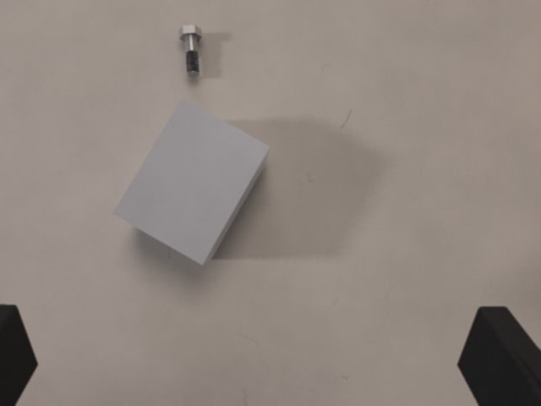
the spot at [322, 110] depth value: 19.3 centimeters
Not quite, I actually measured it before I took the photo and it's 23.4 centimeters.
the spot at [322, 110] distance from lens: 23.4 centimeters
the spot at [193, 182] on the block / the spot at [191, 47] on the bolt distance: 8.6 centimeters
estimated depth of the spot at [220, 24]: 23.5 centimeters
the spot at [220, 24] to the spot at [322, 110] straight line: 7.8 centimeters
